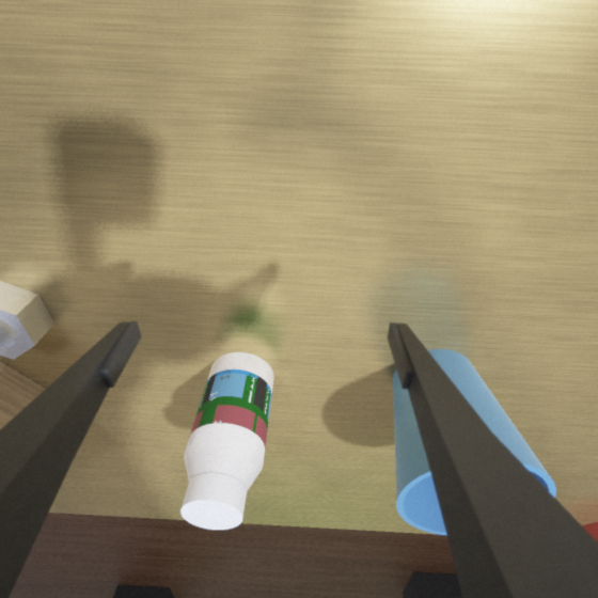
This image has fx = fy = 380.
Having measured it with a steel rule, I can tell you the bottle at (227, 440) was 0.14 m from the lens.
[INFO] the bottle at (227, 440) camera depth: 0.14 m
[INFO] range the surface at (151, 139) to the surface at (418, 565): 1.756 m
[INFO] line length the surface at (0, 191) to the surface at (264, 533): 1.466 m
